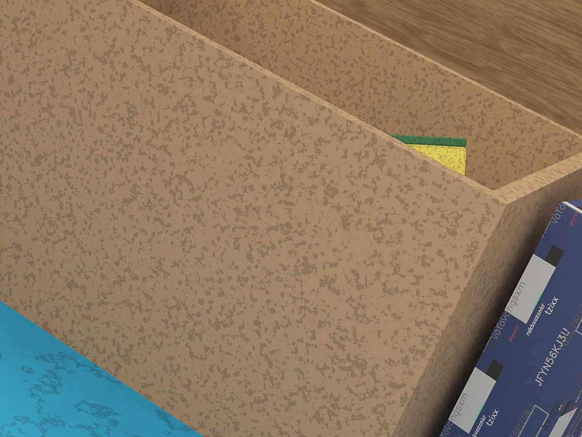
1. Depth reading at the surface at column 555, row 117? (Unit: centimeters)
around 417.7 centimeters
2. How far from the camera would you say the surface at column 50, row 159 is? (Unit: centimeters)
around 76.6 centimeters
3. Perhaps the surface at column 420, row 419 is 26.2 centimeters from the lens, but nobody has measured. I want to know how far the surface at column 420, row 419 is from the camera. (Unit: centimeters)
around 75.3 centimeters
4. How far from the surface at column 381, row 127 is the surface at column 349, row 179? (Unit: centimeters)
around 30.2 centimeters
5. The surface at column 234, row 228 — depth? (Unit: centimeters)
around 71.6 centimeters
